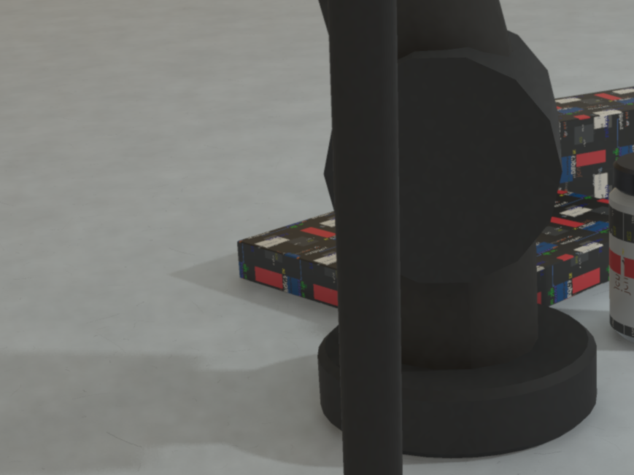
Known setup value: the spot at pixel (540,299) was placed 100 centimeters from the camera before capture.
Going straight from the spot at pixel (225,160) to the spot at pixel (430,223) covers 70.2 centimeters.
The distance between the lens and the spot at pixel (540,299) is 100 centimeters.
